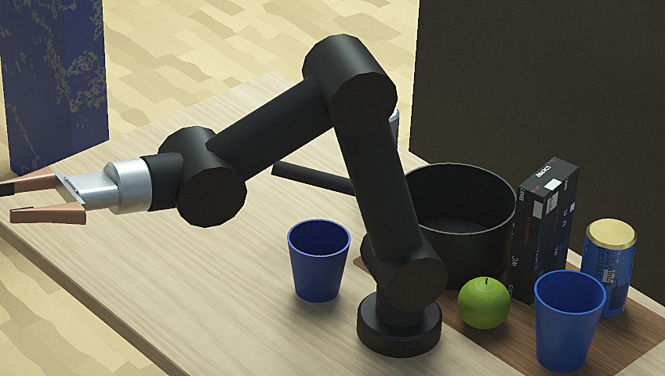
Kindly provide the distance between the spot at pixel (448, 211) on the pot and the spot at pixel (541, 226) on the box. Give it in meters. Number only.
0.24

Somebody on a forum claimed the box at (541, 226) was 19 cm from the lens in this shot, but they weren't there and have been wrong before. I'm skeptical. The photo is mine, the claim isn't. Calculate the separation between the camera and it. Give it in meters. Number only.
2.13

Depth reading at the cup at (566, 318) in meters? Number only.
2.03

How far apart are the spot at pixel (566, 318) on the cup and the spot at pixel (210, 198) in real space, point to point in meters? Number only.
0.47

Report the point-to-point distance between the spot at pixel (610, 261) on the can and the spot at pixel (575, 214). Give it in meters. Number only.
0.66

